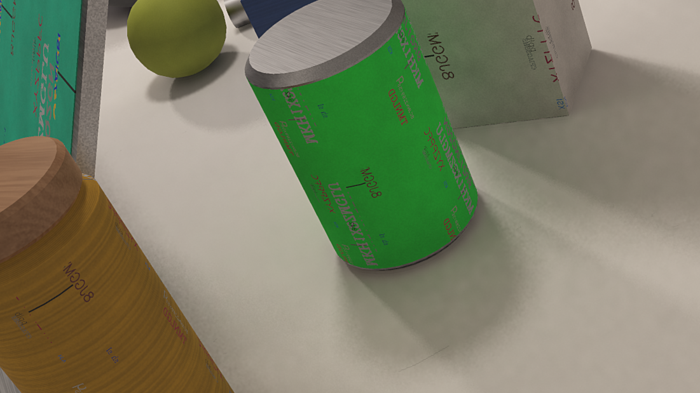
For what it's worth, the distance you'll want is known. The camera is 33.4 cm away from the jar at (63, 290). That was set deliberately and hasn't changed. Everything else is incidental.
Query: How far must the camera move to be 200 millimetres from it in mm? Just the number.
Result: 134
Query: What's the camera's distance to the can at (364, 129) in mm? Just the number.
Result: 432
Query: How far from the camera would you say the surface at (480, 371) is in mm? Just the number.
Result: 408
